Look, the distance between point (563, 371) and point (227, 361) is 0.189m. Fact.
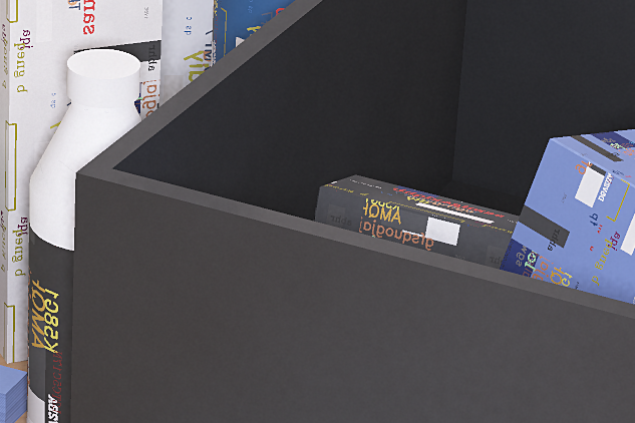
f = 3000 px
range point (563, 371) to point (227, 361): 0.189m.
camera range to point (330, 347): 1.533m.
